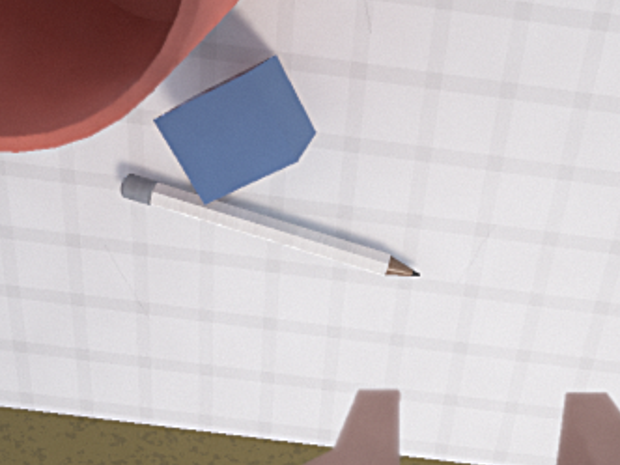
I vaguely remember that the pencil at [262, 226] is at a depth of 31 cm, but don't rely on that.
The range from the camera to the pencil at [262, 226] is 24 cm.
